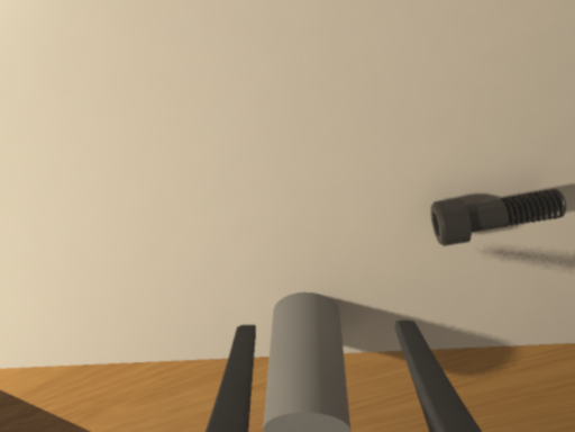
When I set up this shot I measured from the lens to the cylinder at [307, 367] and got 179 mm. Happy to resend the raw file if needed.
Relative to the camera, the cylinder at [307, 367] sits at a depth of 179 mm.
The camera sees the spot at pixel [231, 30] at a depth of 130 mm.
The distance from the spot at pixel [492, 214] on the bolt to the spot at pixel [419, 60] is 74 mm.
